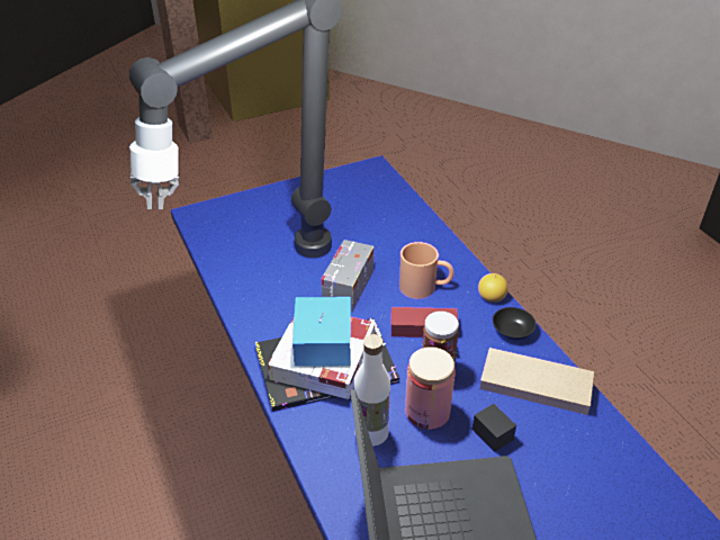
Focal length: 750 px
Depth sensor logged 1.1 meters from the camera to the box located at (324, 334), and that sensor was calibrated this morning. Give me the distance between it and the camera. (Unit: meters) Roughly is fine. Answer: 1.1 meters
